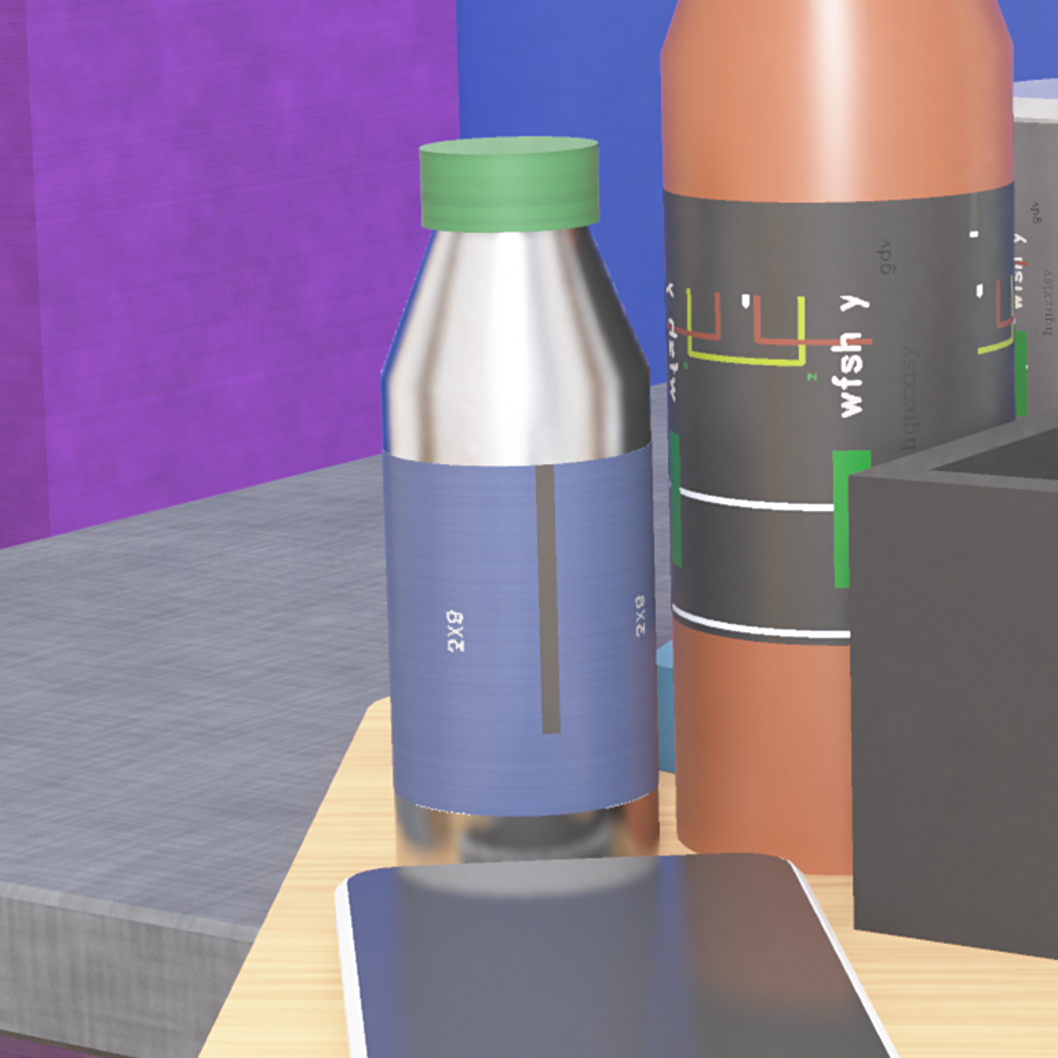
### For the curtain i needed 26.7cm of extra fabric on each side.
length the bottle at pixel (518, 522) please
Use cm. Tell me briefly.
The span of the bottle at pixel (518, 522) along its longest direction is 12.1cm.

